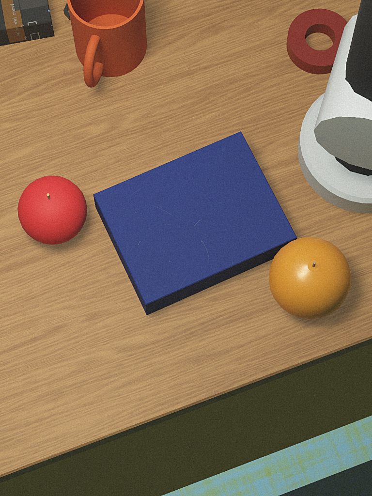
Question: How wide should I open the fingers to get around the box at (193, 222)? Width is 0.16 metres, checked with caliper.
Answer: 0.16 metres

